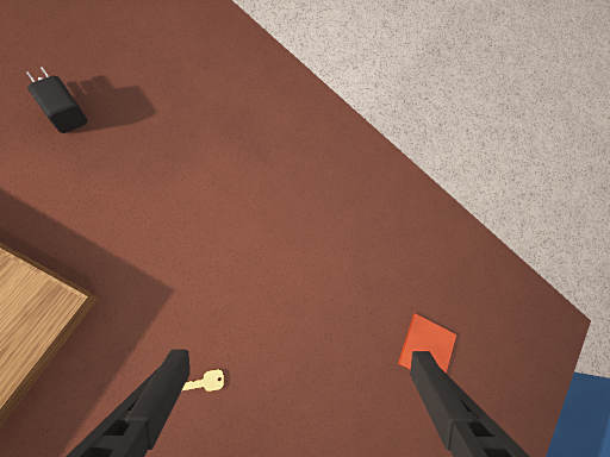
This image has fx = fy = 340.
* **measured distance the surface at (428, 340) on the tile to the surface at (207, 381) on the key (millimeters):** 257
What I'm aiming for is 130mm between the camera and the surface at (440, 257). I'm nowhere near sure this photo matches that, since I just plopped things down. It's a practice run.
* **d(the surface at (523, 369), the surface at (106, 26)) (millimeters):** 658
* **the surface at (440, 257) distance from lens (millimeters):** 447
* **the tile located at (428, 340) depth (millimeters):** 412
